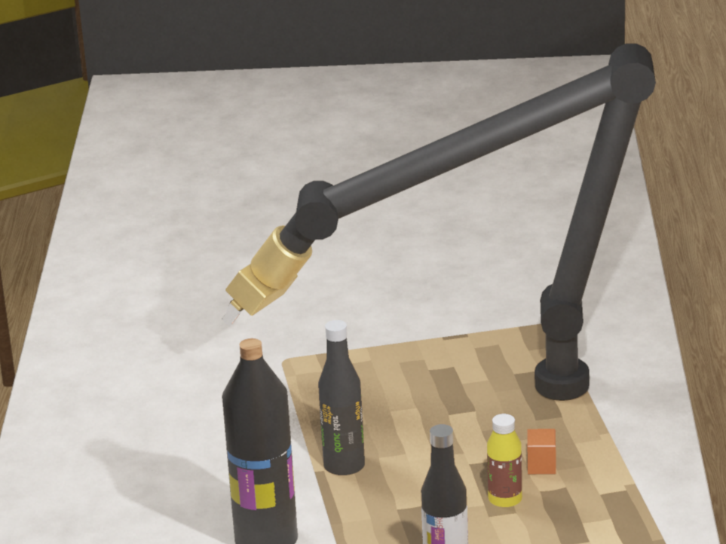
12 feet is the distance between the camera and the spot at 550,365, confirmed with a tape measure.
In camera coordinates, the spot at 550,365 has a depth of 12 feet.
